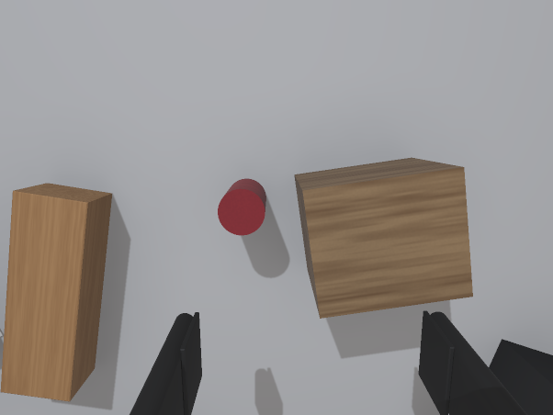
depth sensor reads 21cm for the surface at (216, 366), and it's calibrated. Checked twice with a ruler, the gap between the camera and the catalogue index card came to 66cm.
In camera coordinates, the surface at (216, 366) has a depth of 21cm.
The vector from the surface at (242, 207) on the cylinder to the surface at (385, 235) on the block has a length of 5cm.
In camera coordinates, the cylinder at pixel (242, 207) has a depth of 16cm.
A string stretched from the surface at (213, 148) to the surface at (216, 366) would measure 10cm.
